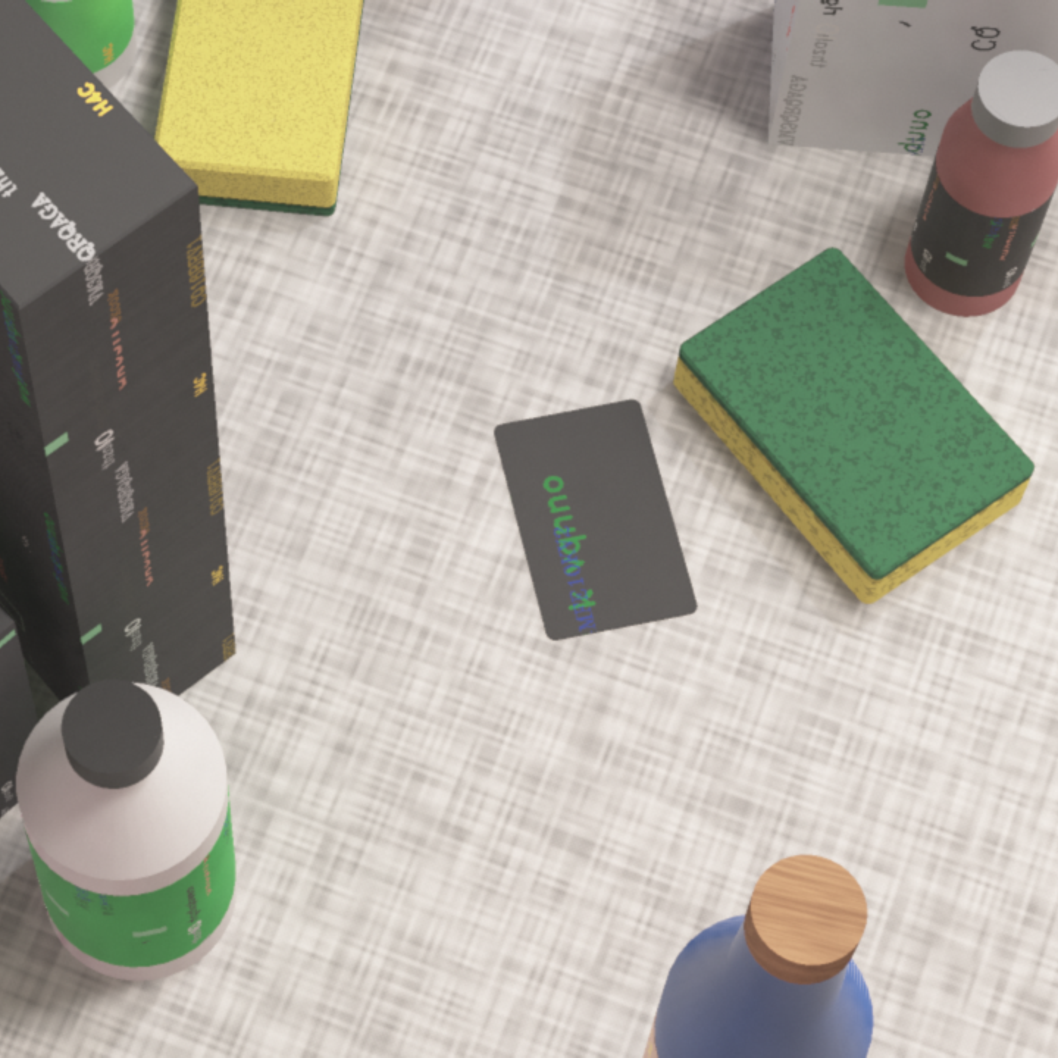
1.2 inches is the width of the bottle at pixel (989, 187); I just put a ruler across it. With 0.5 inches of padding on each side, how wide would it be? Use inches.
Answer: 2.2 inches
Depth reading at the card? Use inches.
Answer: 33.4 inches
